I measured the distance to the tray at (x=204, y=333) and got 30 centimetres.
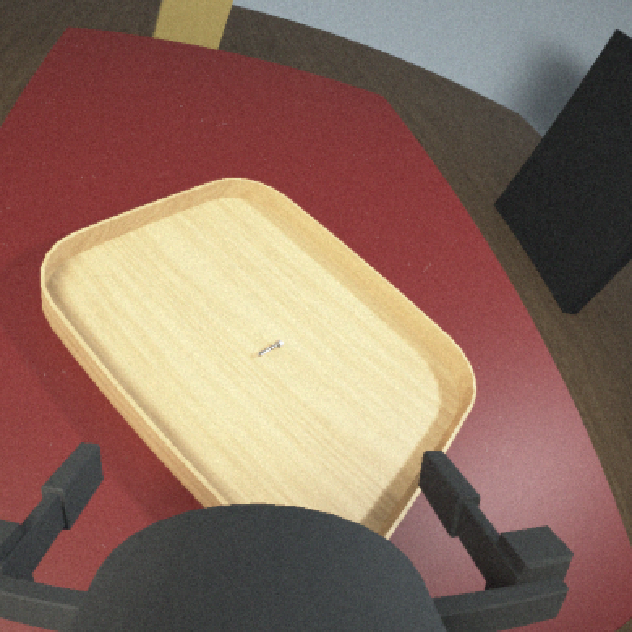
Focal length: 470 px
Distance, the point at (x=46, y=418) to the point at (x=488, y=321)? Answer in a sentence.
The segment joining the point at (x=46, y=418) and the point at (x=488, y=321) has a length of 40 centimetres.
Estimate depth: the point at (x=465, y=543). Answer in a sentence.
The distance from the camera to the point at (x=465, y=543) is 11 centimetres.
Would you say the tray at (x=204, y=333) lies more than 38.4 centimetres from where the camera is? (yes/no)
no
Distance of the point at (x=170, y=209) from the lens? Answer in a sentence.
The range from the camera to the point at (x=170, y=209) is 35.4 centimetres.
